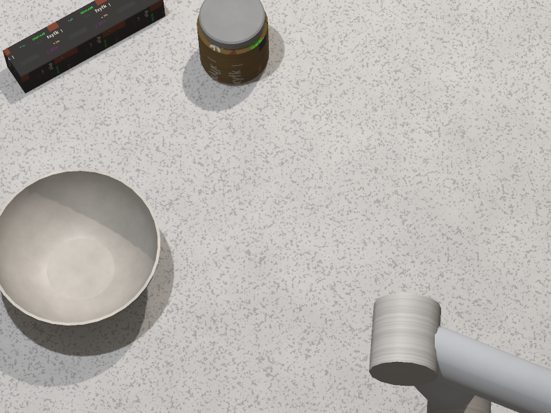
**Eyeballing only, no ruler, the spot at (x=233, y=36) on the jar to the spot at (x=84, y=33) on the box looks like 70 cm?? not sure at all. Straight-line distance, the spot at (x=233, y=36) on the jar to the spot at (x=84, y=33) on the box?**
19 cm

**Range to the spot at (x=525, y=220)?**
213 cm

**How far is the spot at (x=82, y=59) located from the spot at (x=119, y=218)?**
22 cm

